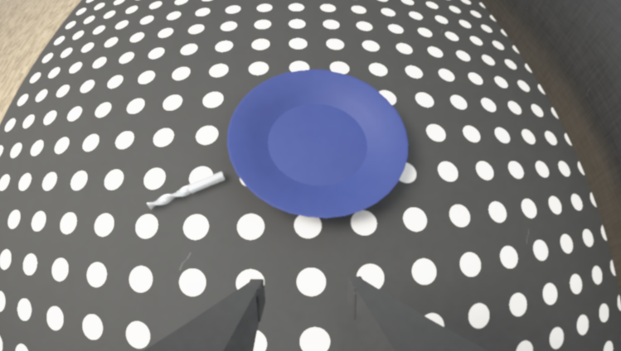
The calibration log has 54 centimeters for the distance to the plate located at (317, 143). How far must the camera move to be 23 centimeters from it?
It works out to 31 centimeters.
